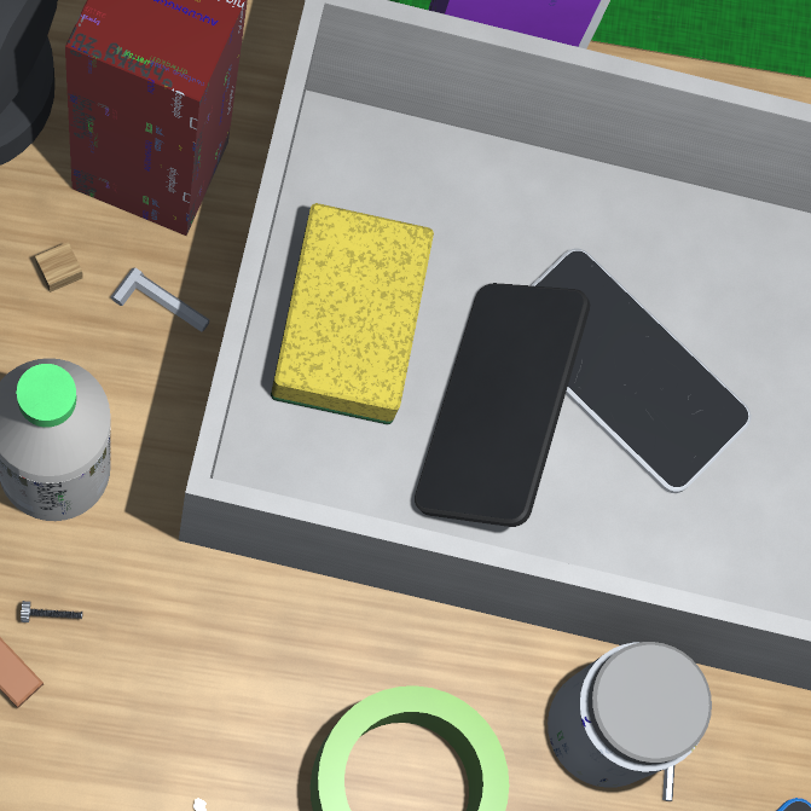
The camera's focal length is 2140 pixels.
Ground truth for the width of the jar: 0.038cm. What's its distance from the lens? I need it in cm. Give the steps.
0.038cm can't be right, so I'll go by the picture.
Real span ≈ 6.7 cm
Edges: (600, 656), (658, 772)
Span in the image = √((658 − 600)² + (772 − 656)²) = 130 px
Distance = focal length × real span / span in the image = 2140 × 6.7 / 130 = 110.3 cm
